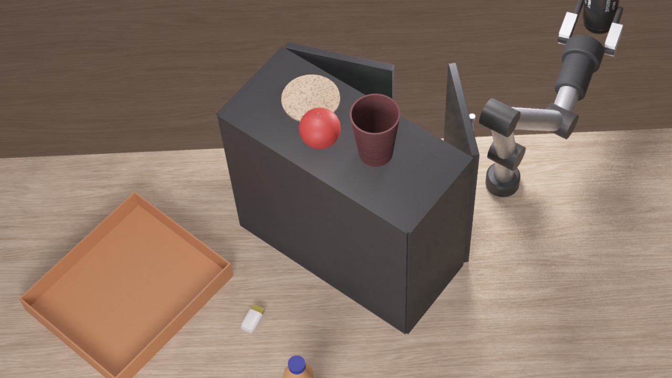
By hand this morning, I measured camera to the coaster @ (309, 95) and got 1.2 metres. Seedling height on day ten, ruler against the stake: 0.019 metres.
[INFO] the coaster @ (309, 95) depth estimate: 1.2 metres
